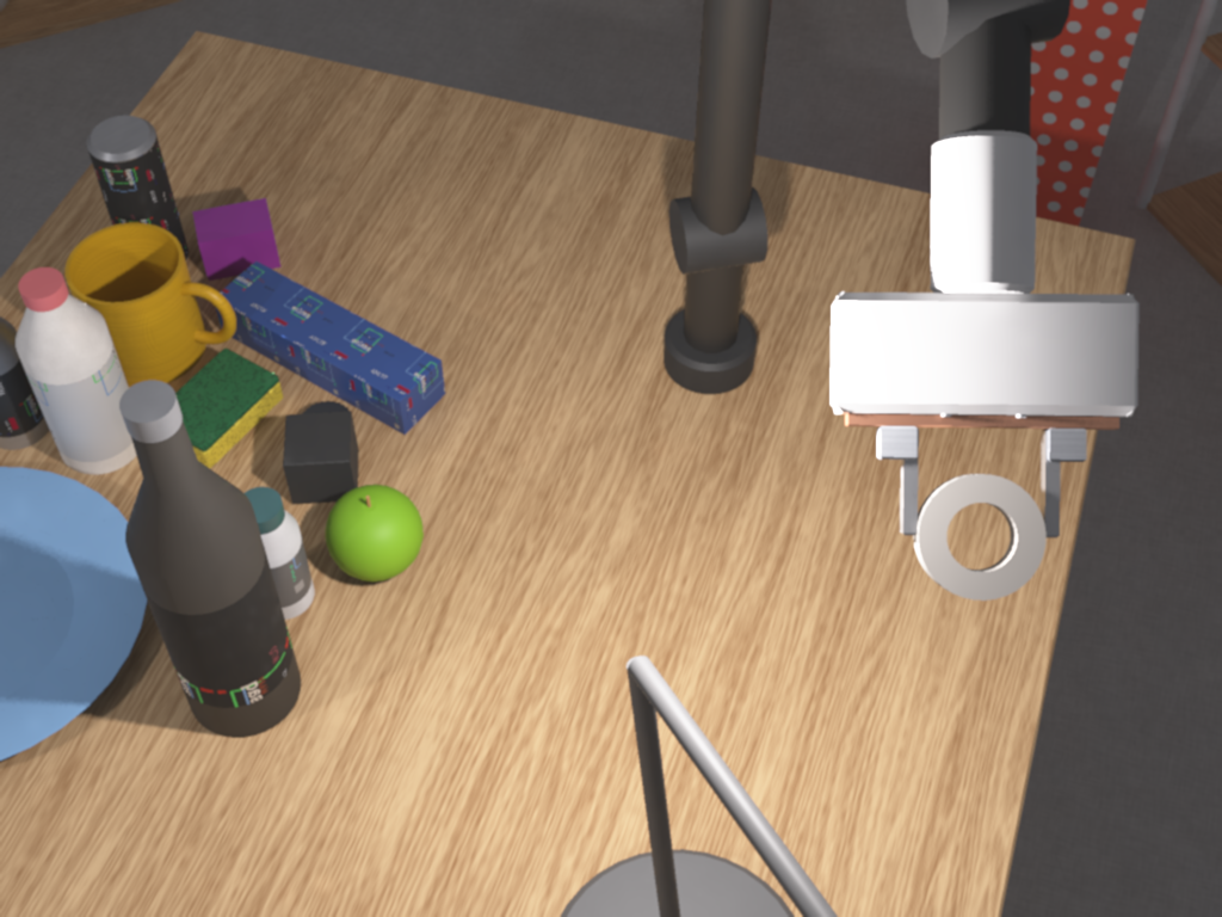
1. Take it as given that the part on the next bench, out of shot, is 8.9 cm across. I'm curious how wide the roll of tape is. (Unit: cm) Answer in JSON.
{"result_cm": 5.8}
